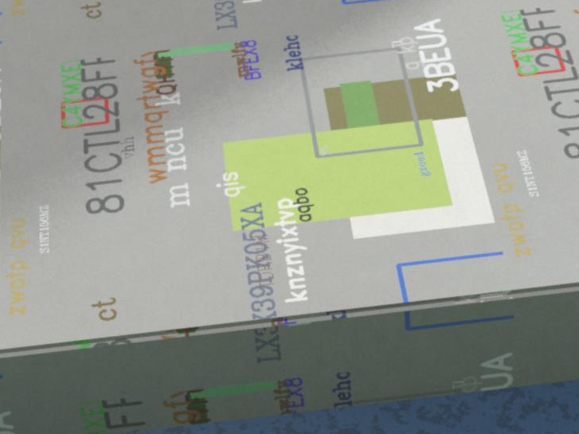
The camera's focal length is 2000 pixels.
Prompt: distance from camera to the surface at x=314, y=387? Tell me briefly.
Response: 13.4 inches.

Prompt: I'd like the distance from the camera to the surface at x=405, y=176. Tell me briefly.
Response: Maybe 14 inches.

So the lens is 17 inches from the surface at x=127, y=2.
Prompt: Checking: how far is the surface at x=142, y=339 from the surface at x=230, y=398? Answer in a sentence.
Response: I get 0.9 inches.

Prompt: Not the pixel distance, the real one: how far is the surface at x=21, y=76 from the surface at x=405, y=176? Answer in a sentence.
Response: It comes to 3.4 inches.

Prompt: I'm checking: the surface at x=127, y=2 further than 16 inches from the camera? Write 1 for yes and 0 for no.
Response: 1

